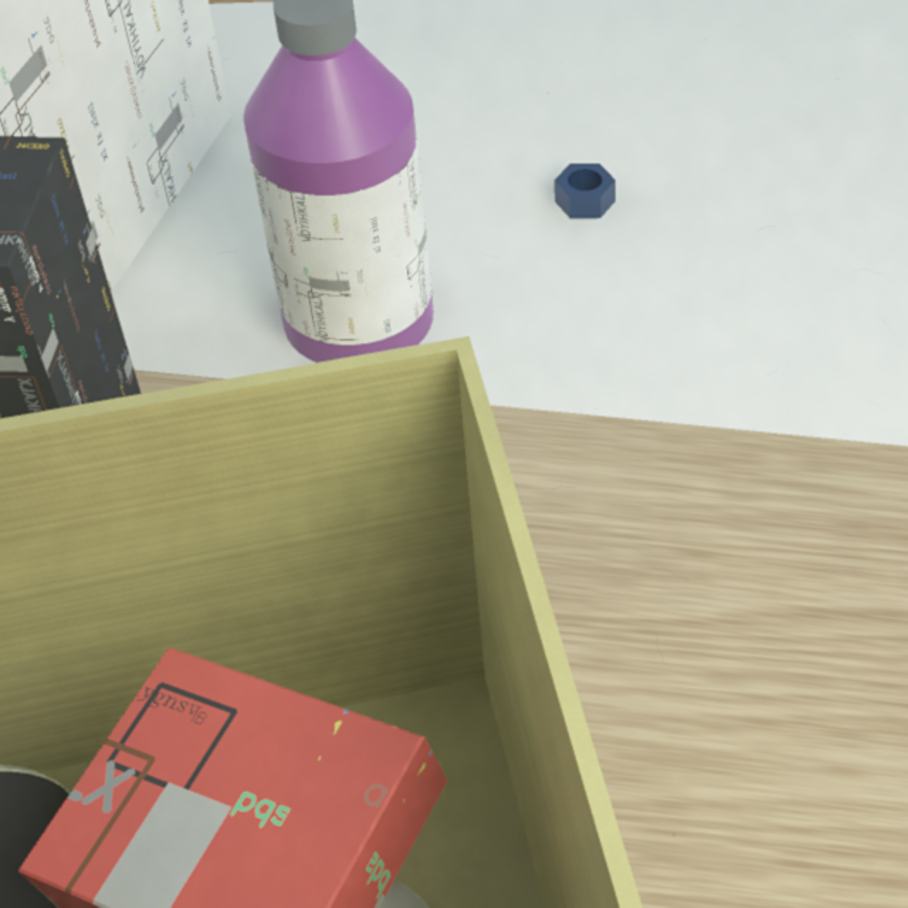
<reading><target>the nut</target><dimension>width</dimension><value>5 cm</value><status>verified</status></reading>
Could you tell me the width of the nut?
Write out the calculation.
Physical span = 5.0 cm (as stated)
So the width is 5.0 cm.
